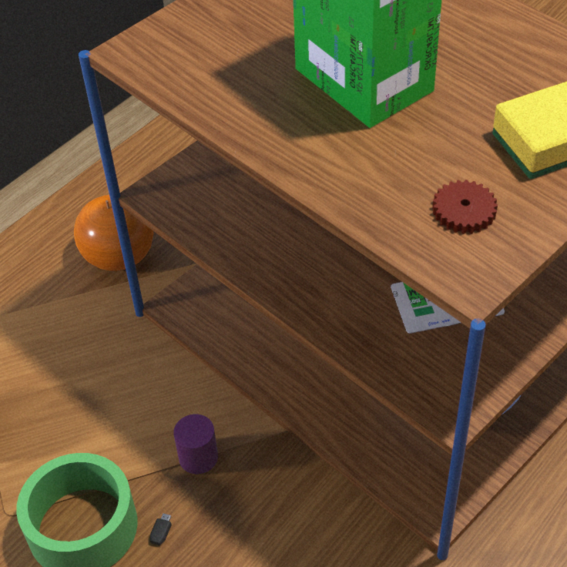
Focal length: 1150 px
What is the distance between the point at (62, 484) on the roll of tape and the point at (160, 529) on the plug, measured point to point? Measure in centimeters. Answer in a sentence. A string stretched from the point at (62, 484) on the roll of tape to the point at (160, 529) on the plug would measure 9.8 centimetres.
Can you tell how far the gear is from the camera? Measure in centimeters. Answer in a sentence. Measured from the camera, the gear is 80.7 centimetres away.
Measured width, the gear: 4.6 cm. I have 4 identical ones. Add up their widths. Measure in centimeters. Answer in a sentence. It works out to 18.4 centimetres.
